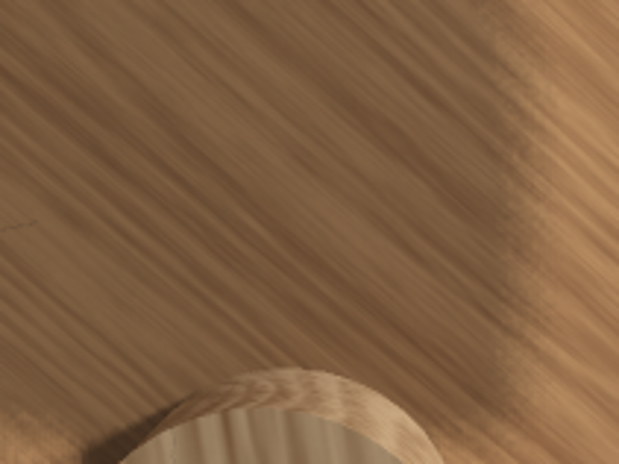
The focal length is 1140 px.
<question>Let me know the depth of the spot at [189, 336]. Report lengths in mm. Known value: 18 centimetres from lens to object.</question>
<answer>180 millimetres</answer>
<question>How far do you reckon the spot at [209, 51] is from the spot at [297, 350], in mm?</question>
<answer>47 millimetres</answer>
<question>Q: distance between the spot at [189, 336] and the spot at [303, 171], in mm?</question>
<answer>31 millimetres</answer>
